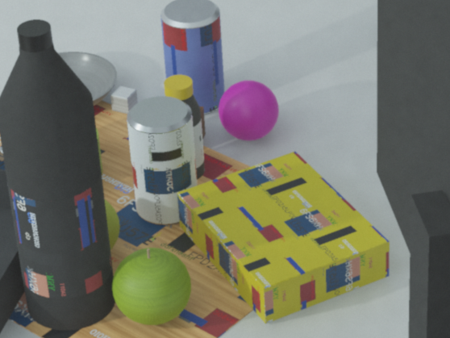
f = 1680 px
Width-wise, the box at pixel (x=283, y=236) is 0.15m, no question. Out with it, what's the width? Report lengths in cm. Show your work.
True size = 15.0 cm, as given
Answer: 15.0 cm
